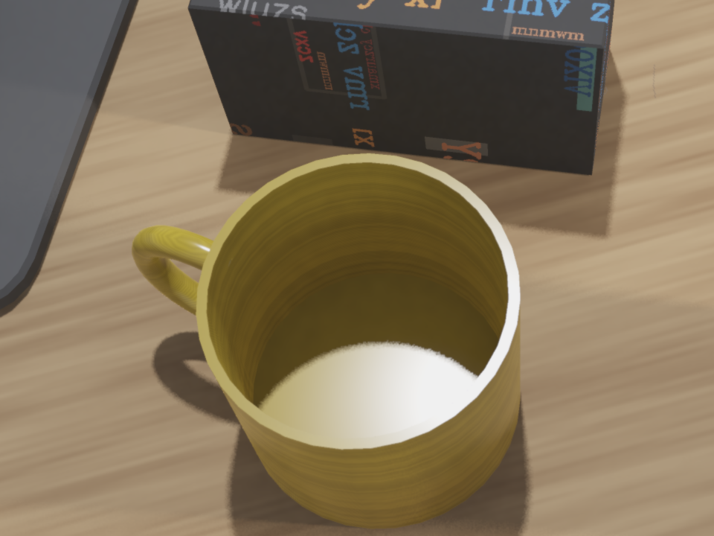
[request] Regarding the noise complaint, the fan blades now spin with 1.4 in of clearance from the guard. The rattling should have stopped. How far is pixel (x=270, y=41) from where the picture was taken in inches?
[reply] 17.4
